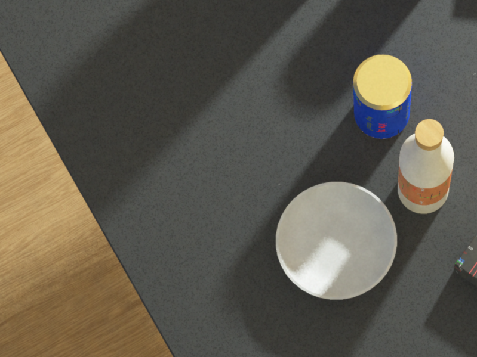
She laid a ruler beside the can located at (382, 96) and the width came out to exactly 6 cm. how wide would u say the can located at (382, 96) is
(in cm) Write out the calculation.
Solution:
True size: about 6.0 cm (from the question)
So the width is 6.0 cm.
